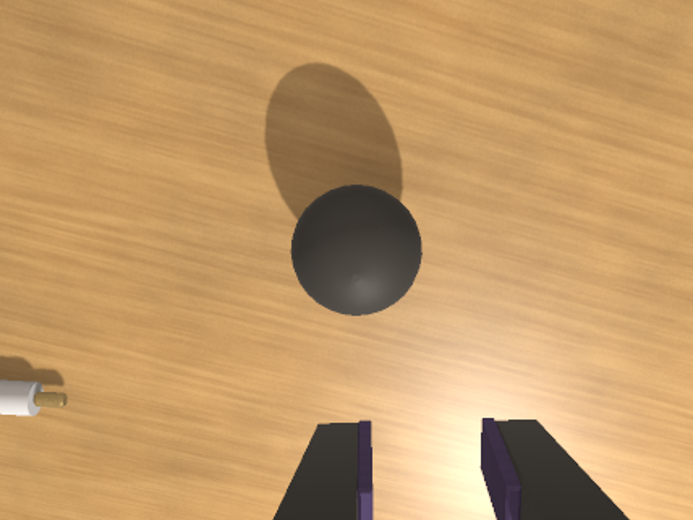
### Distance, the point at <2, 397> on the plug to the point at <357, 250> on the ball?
15 cm

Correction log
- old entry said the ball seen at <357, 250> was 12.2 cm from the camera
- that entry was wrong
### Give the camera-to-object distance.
18.6 cm

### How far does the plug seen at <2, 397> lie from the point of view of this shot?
24.3 cm

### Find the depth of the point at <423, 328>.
24 cm

